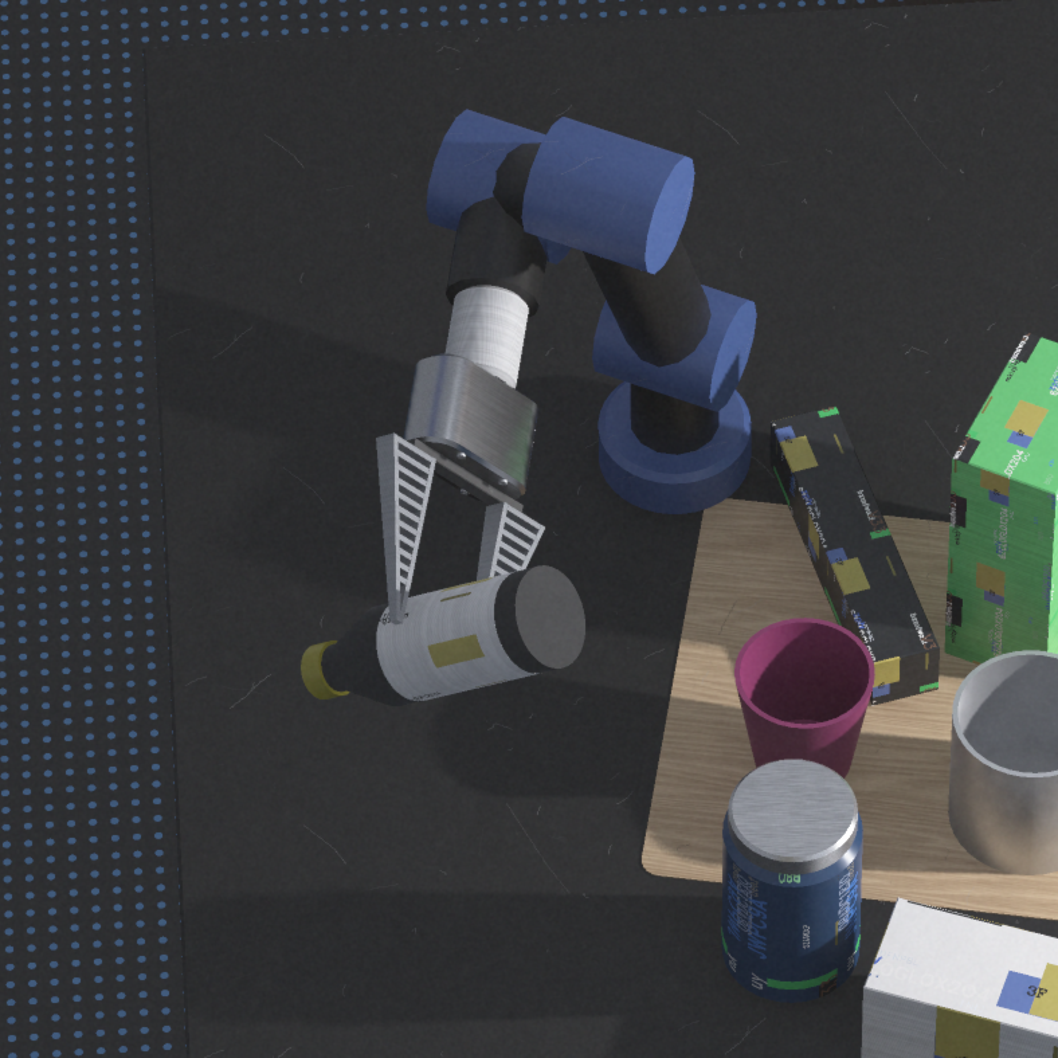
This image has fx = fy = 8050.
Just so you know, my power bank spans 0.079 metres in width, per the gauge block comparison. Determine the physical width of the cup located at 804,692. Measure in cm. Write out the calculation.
Depth ≈ 443.0 cm
Edge pixels: (736, 687), (868, 703)
Apparent size = √((868 − 736)² + (703 − 687)²) = 133 px
Physical size = depth × apparent size ÷ focal length = 443.0 × 133 ÷ 8050 = 7.3 cm
